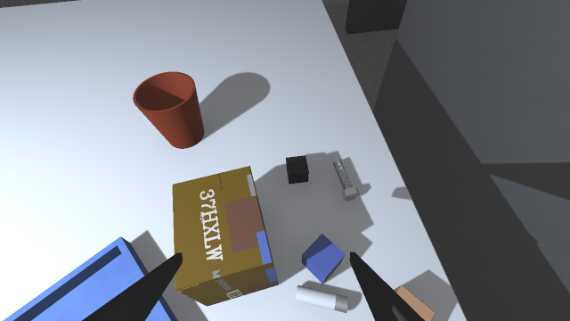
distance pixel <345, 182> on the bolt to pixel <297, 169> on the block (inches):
2.4
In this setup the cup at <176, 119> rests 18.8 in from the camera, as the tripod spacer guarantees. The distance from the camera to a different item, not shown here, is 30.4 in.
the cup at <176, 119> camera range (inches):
18.8
